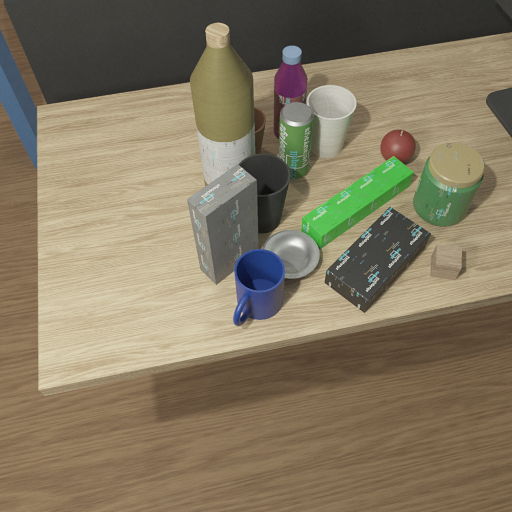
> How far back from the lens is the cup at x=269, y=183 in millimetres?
914 millimetres.
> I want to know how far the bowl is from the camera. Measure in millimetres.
The depth is 903 millimetres.
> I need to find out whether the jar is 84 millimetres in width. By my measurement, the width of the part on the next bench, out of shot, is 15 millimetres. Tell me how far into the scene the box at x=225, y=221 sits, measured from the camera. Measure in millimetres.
Looks like 770 millimetres.
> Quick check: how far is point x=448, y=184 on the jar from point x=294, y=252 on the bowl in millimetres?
I'd say 254 millimetres.
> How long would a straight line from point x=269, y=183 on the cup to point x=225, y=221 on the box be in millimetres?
Around 173 millimetres, point to point.
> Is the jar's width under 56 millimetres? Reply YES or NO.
NO.
